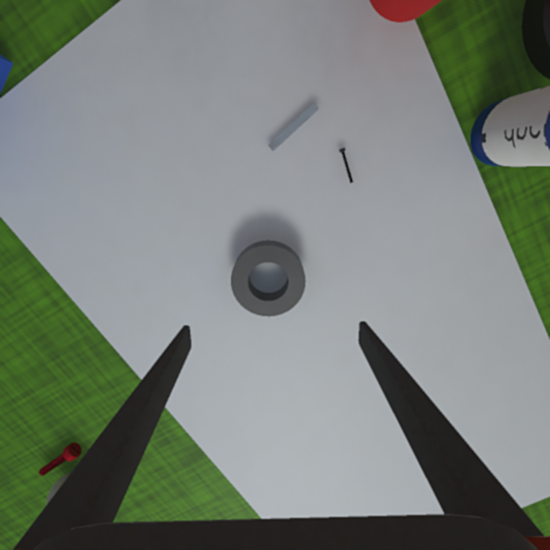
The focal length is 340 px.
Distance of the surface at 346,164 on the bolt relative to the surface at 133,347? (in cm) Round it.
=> 24 cm.
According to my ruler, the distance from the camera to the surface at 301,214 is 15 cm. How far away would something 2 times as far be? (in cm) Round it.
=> 30 cm.
